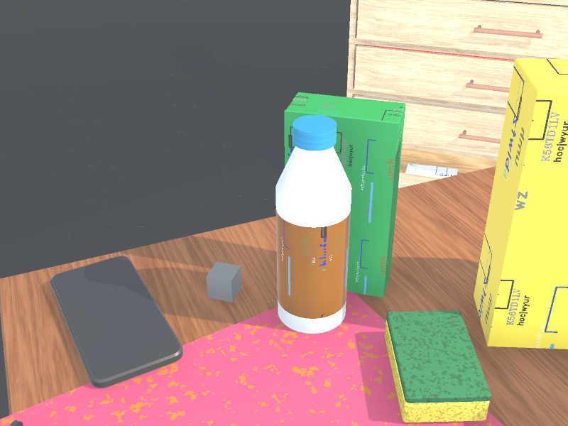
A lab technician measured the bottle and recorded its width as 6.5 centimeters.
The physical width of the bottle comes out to 6.5 centimeters.
